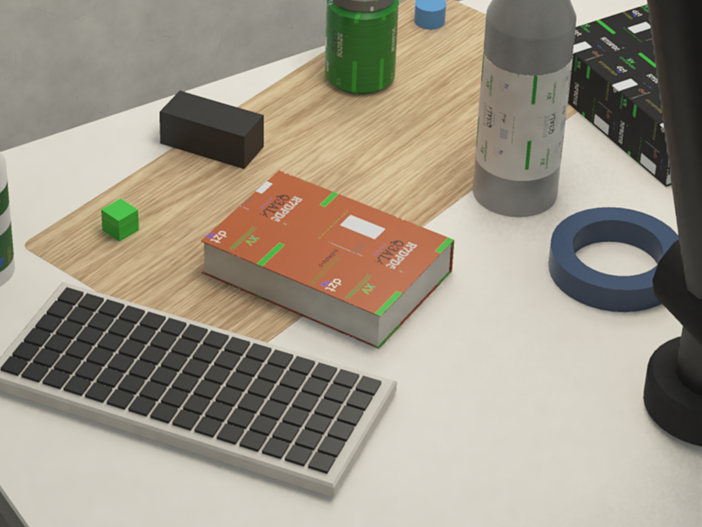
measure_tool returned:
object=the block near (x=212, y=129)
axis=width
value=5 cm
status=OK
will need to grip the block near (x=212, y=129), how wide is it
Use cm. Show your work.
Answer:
Actual span = 5.0 cm (from the question)
So the width is 5.0 cm.
